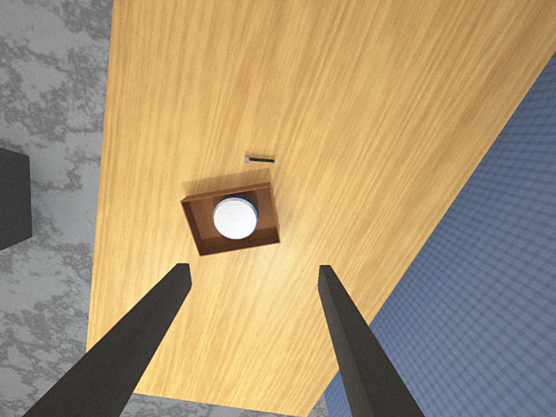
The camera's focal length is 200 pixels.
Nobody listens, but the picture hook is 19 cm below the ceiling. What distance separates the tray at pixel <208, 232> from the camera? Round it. 42 cm
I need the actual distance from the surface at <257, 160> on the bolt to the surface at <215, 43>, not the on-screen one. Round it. 19 cm
